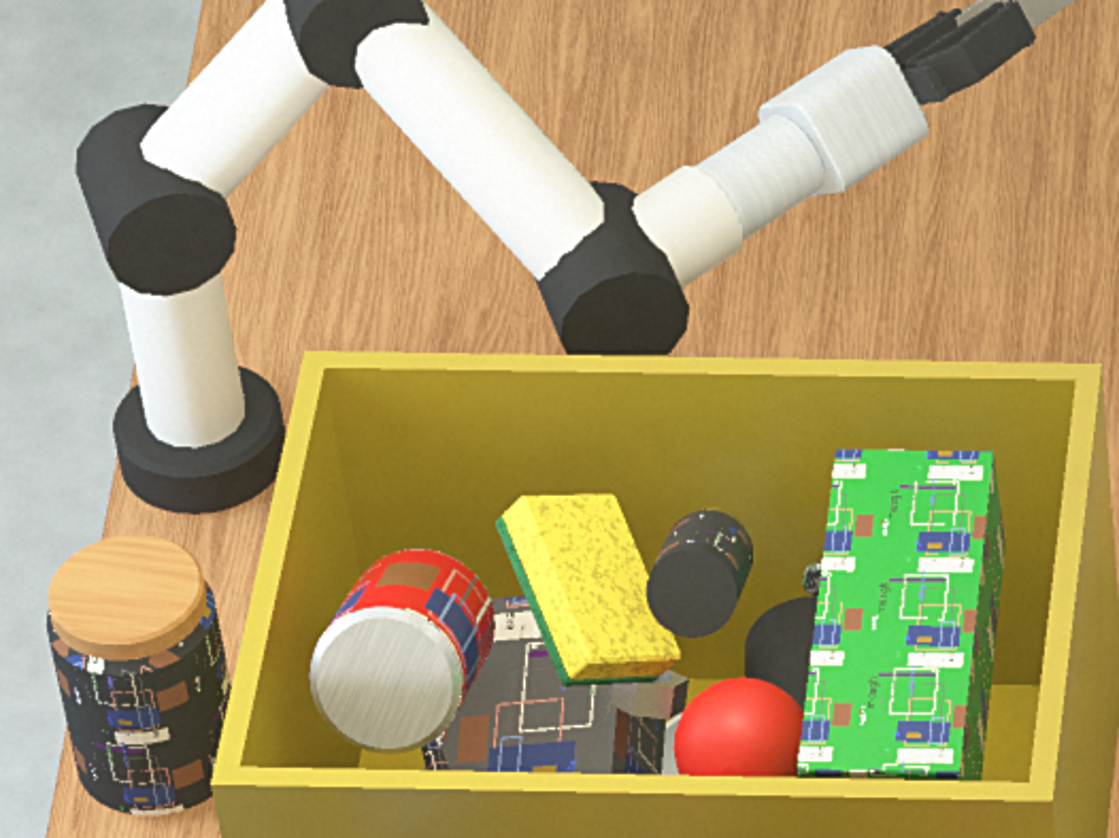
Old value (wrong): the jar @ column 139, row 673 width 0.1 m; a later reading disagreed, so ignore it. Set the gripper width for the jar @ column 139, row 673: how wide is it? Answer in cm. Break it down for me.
Distance from the camera ≈ 390.5 cm
Opposite edges: (61, 691), (224, 658)
Span in the image = sqrt((224 - 61)^2 + (691 - 658)^2) = 166 px
Focal length ≈ 7760 px
Real span = distance from the camera * span in the image / focal length = 390.5 * 166 / 7760 = 8.4 cm
